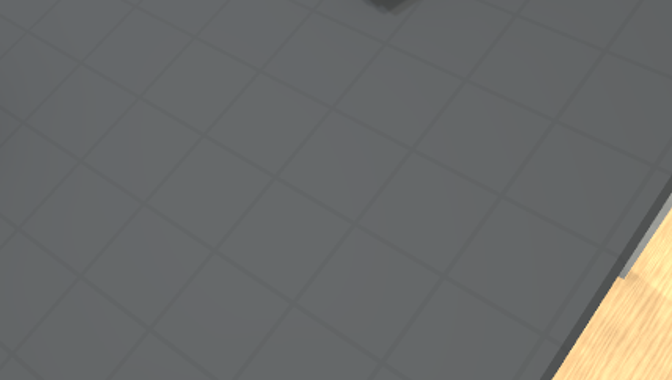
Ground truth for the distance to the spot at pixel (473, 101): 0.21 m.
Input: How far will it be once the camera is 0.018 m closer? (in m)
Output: 0.192 m
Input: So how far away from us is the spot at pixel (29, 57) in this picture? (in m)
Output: approximately 0.238 m
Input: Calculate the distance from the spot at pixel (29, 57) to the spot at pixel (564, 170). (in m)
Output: approximately 0.175 m
